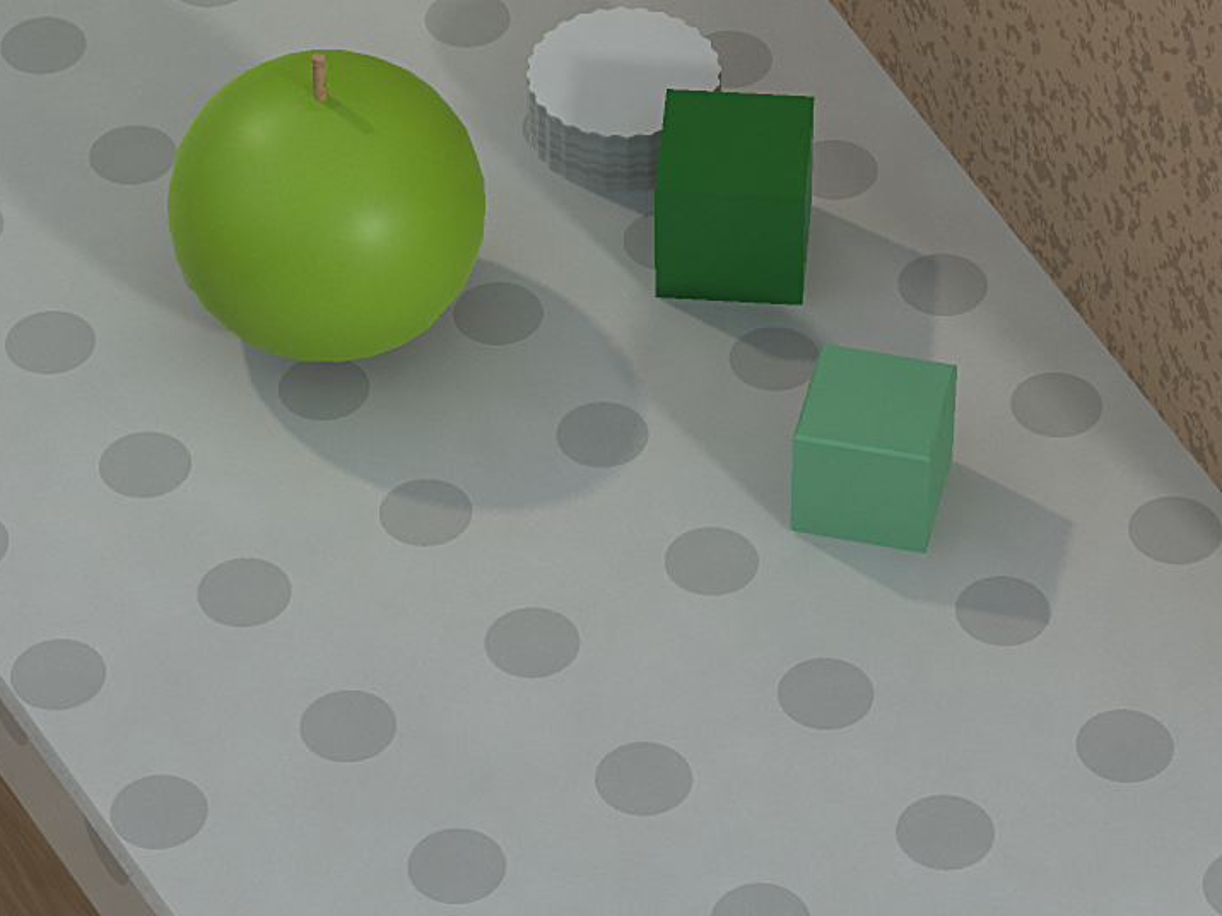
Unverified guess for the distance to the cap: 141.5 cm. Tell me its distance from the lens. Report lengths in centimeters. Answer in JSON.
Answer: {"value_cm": 113.9}
